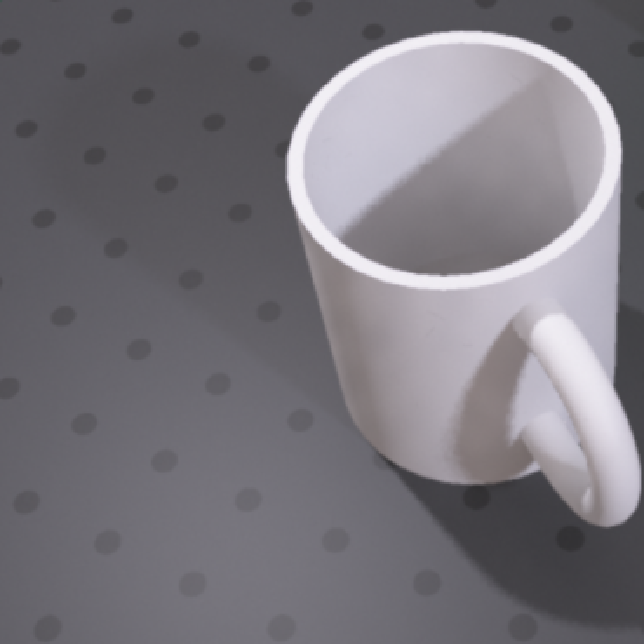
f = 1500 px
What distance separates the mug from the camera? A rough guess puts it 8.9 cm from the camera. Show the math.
Real size ≈ 10.1 cm
Edges: (446, 34), (473, 482)
Size in pixels = √((473 - 446)² + (482 - 34)²) = 449 px
Depth = focal length · real size / size in pixels = 1500 · 10.1 / 449 = 33.7 cm
